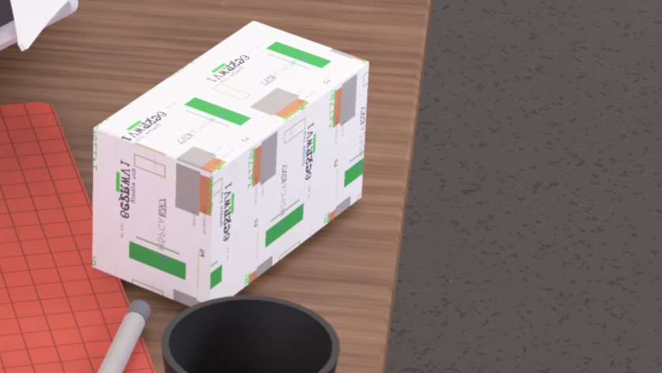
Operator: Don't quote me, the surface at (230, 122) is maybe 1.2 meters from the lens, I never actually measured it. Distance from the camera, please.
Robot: Around 1.48 meters
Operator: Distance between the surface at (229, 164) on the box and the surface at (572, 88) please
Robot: Around 1.59 meters
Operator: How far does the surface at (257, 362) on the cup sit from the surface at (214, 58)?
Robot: Around 0.21 meters
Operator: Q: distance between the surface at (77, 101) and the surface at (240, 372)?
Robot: Around 0.31 meters
